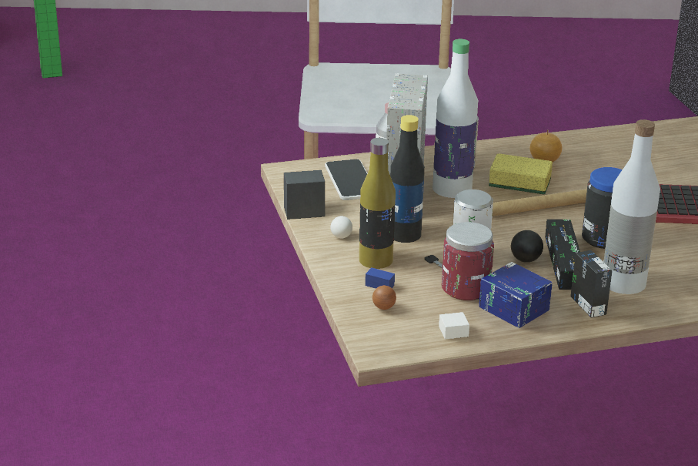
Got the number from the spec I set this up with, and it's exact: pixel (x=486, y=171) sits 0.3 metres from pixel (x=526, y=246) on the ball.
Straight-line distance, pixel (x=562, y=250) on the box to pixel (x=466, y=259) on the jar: 0.2 metres.
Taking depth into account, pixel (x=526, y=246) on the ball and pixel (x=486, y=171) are 0.3 metres apart.
